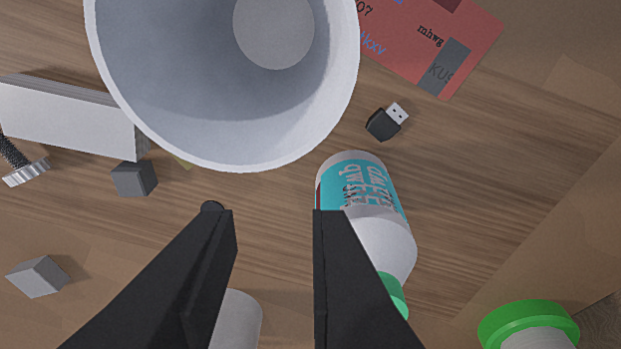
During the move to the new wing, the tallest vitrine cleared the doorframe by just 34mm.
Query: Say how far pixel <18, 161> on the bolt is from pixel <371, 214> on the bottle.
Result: 252mm
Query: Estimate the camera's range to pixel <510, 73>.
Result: 197mm
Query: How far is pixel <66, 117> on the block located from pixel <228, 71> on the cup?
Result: 121mm
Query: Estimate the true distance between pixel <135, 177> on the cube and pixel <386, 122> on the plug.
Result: 182mm
